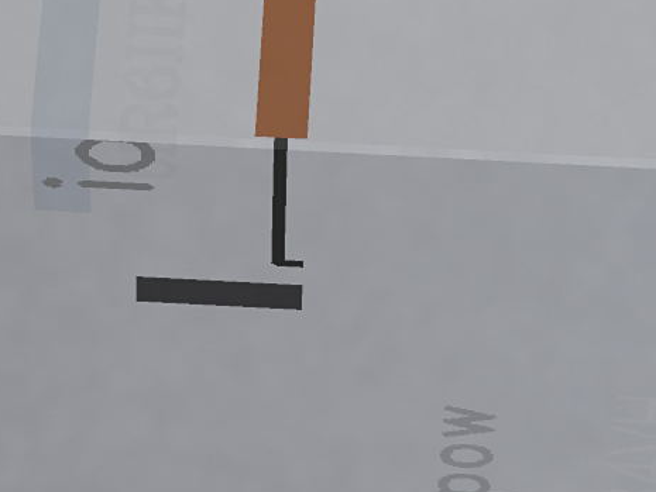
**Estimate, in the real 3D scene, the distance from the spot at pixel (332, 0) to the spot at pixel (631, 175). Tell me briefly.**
I'd say 1.6 in.

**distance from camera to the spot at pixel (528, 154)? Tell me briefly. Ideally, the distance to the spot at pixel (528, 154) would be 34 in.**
Around 23.7 in.

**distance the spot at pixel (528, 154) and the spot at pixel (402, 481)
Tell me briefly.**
About 3.3 in apart.

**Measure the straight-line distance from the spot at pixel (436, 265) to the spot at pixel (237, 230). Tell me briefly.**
Close to 1 in.

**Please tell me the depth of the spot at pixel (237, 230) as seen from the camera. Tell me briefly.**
The camera is 24.4 in from the spot at pixel (237, 230).

